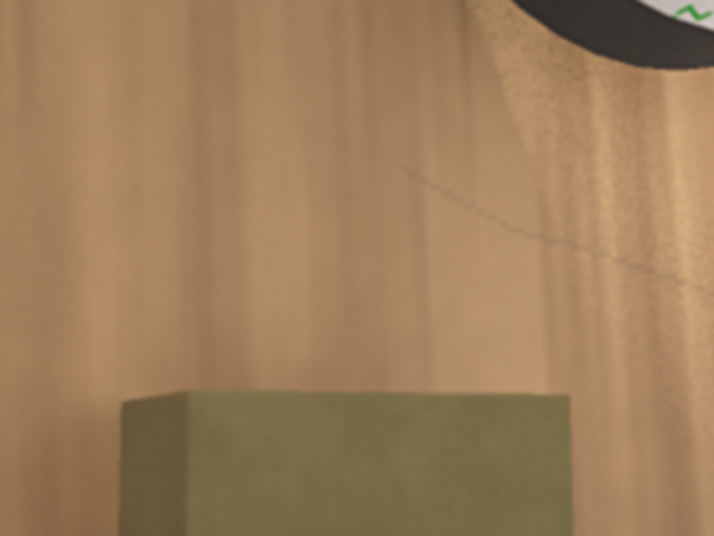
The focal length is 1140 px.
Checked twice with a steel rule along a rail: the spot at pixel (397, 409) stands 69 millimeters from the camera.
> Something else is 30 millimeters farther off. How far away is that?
99 millimeters
